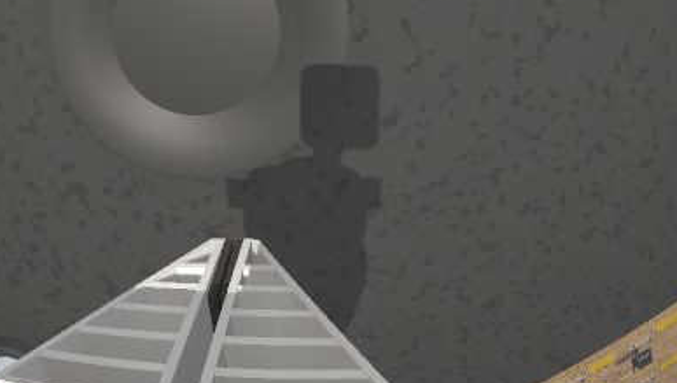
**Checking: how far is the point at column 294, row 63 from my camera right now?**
32.5cm

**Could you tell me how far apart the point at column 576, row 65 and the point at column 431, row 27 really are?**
12.6cm

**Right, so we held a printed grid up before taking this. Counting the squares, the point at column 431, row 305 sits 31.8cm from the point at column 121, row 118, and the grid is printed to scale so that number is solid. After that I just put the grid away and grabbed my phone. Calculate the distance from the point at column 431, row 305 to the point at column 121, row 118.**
31.8cm

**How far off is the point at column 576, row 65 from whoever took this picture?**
34.8cm

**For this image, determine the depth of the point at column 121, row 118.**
33cm

